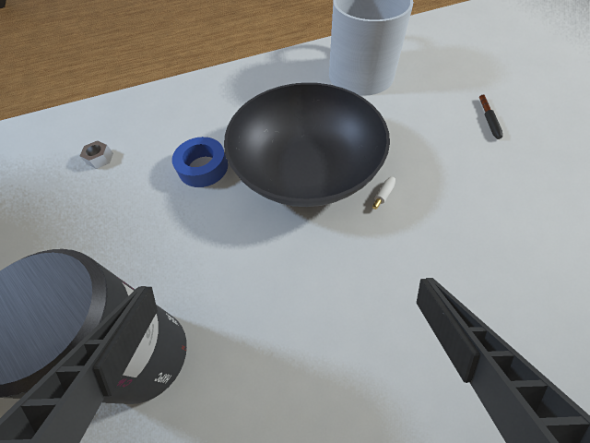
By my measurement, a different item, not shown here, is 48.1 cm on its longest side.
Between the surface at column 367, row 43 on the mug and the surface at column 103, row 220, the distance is 32.8 cm.
